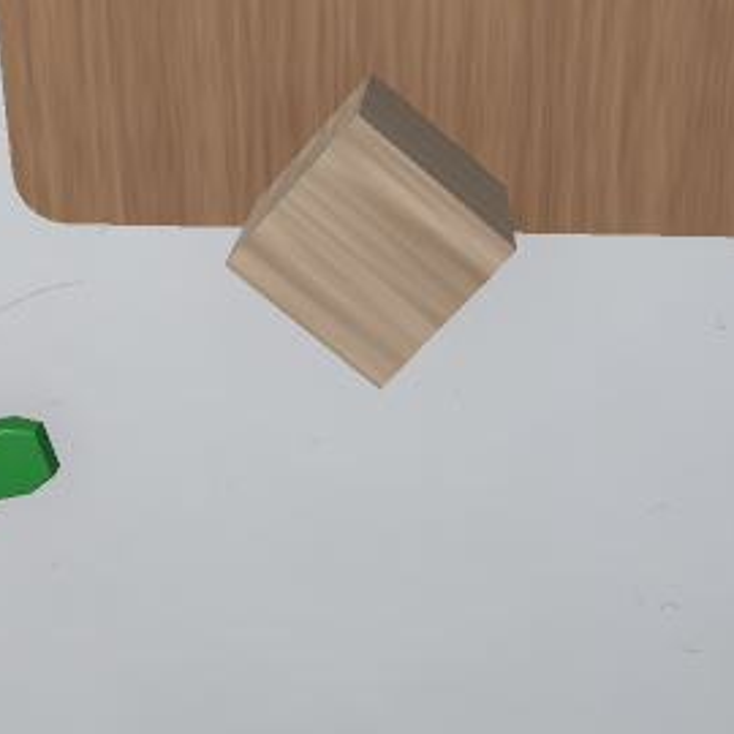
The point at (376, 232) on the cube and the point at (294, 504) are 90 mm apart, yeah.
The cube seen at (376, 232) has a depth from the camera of 192 mm.
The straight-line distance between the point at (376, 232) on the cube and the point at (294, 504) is 90 mm.
